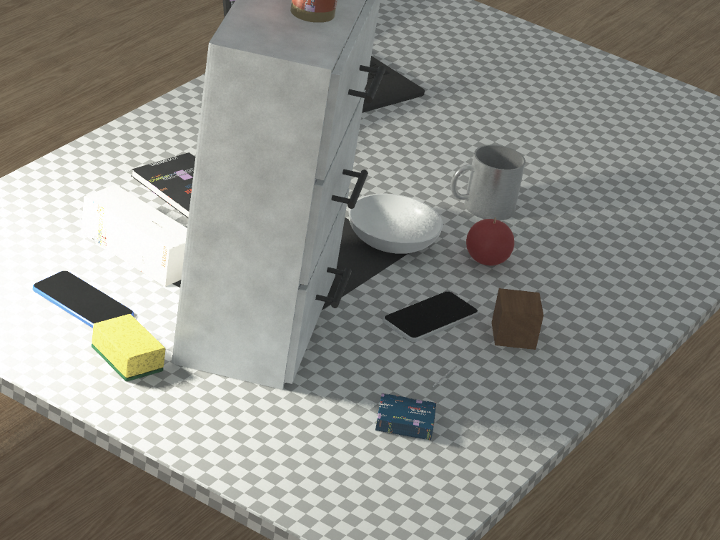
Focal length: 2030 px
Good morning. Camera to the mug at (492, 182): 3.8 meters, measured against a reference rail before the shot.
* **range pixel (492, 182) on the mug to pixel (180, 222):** 0.6 meters
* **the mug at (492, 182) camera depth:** 3.8 meters
